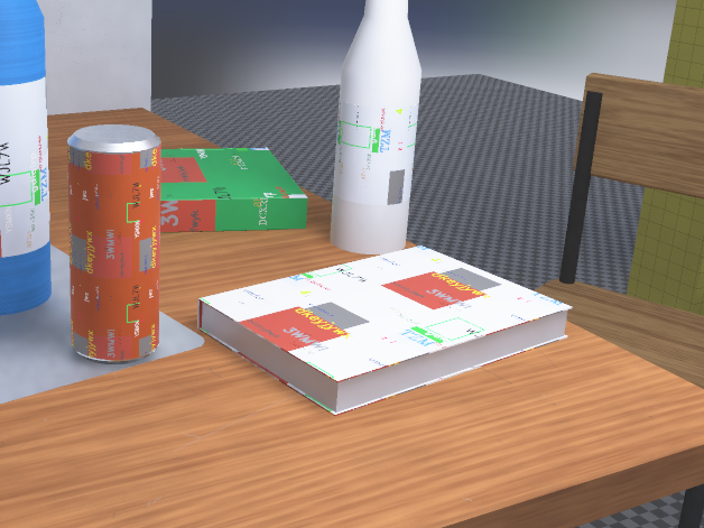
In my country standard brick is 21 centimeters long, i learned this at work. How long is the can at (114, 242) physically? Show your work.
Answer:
Depth ≈ 61.0 cm
Edge pixels: (114, 124), (114, 363)
Size in pixels = 363 − 124 = 239 px
Focal length ≈ 1060 px
Physical size = depth × size in pixels / focal length = 61.0 × 239 / 1060 = 13.8 cm
